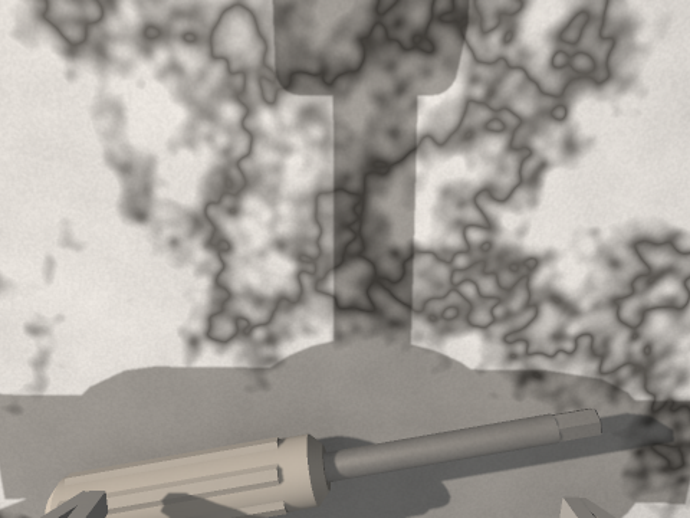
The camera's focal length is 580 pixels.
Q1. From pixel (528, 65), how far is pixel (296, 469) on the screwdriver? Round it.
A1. about 10 cm

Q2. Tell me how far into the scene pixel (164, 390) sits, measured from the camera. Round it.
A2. about 14 cm

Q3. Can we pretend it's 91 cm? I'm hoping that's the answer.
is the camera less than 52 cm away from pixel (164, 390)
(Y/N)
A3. Y

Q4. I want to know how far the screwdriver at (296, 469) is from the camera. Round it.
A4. about 13 cm

